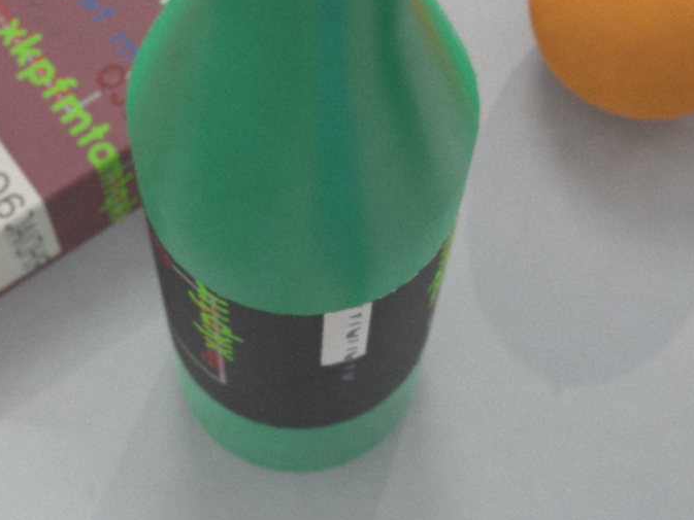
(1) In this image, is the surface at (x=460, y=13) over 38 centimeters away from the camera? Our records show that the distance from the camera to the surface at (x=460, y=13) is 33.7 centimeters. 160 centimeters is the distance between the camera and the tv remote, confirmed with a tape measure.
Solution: No.
